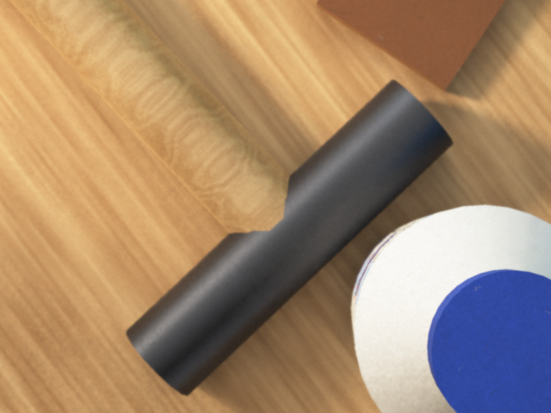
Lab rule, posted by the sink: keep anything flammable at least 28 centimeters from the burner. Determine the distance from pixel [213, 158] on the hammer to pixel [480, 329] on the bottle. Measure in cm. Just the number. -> 16.6
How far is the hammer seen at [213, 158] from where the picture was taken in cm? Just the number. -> 39.4
